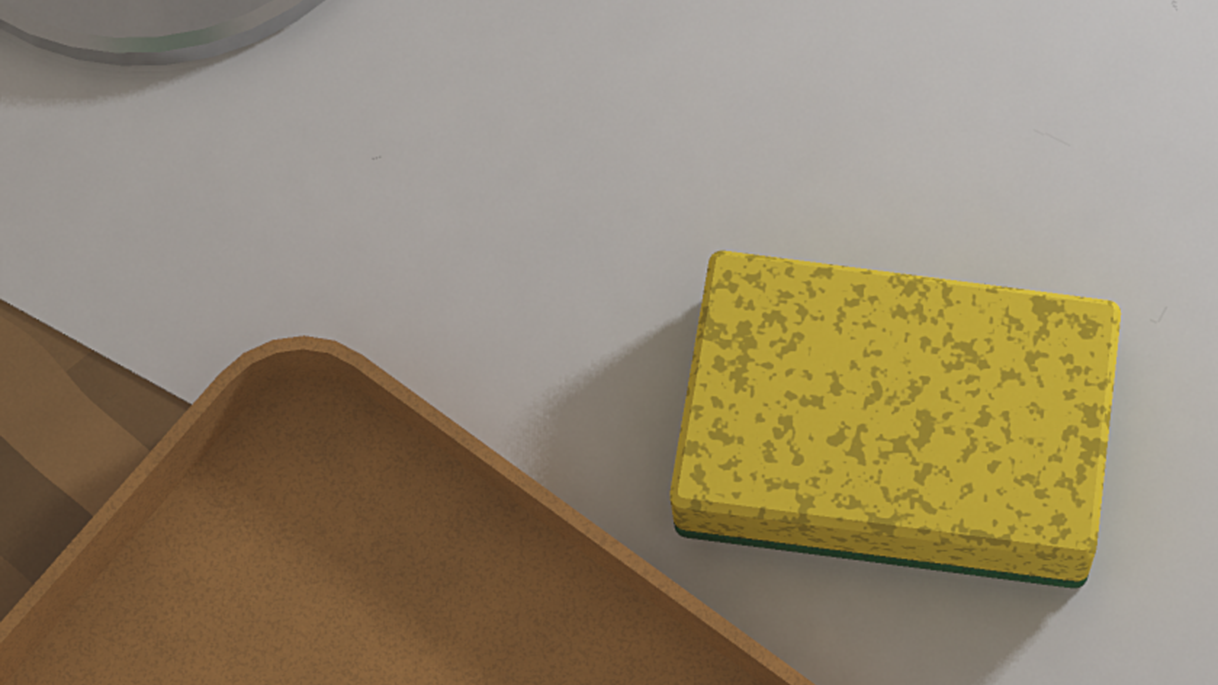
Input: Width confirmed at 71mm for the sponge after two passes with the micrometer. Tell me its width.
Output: 71mm
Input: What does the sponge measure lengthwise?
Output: 103mm
